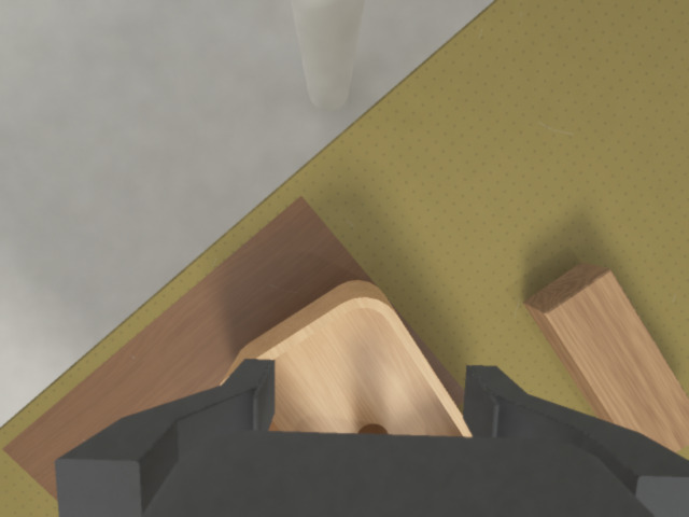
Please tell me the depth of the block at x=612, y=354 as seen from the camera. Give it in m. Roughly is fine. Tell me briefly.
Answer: Looks like 0.29 m.
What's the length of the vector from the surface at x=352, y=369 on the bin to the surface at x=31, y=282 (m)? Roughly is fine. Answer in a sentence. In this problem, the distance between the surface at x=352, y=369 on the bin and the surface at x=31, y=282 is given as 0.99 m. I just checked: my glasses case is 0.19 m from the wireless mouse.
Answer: You said it's 0.99 m.
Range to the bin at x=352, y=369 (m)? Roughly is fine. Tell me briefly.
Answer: 0.33 m from the camera.
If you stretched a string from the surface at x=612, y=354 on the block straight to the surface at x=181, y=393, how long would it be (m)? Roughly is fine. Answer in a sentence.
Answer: I get 0.34 m.
